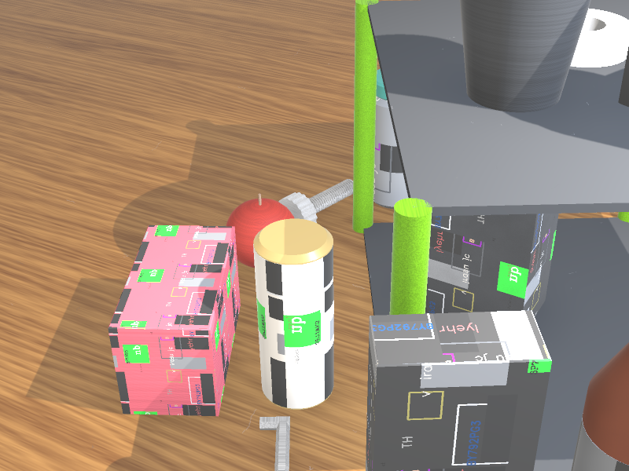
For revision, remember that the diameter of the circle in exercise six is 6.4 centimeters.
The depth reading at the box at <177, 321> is 60 centimeters.
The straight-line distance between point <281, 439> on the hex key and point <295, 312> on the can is 9 centimeters.
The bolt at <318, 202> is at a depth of 84 centimeters.
